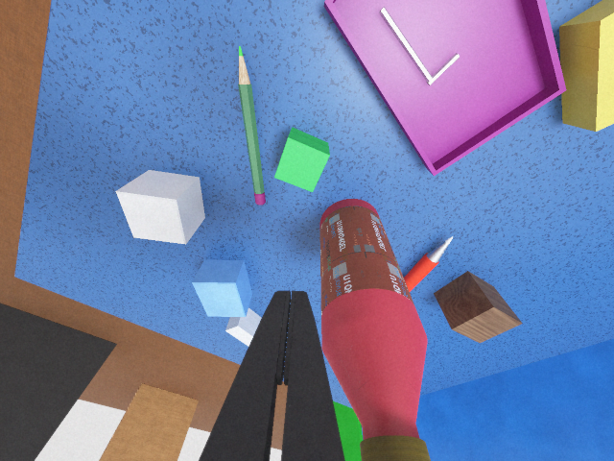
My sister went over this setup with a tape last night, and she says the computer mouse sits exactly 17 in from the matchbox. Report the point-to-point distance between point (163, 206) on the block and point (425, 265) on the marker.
10.8 in.
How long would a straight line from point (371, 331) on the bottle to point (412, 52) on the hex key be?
7.3 in.
